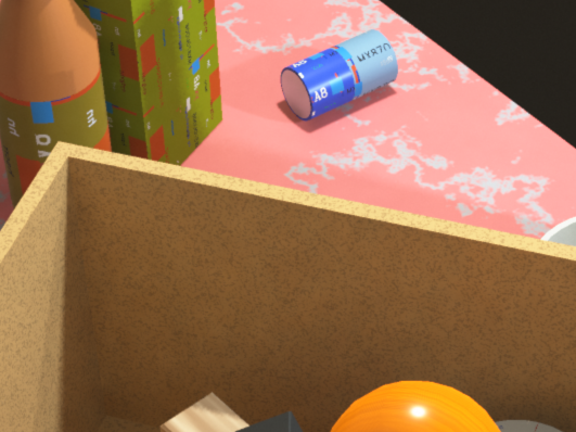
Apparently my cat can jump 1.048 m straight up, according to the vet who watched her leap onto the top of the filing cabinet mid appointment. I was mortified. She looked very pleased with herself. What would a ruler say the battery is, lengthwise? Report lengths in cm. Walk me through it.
Depth: about 108.0 cm
Edges: (285, 98), (393, 51)
Apparent size = sqrt((393 - 285)^2 + (98 - 51)^2) = 118 px
Focal length: about 1870 px
True size = depth * apparent size / focal length = 108.0 * 118 / 1870 = 6.8 cm
